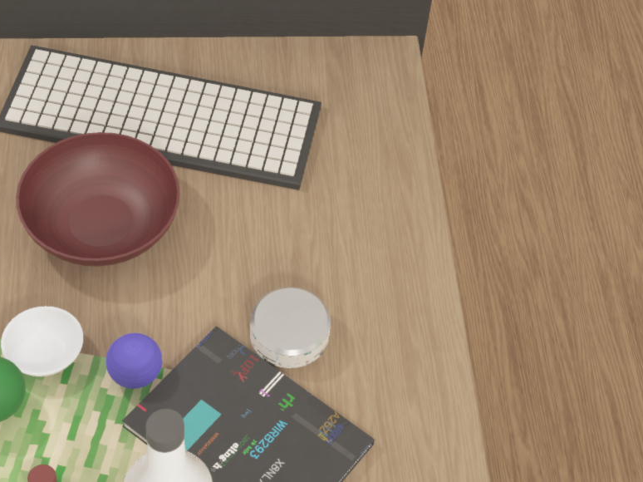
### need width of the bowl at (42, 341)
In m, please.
0.07 m

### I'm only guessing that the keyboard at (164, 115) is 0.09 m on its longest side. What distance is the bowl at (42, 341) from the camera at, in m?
1.49 m

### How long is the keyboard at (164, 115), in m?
0.36 m

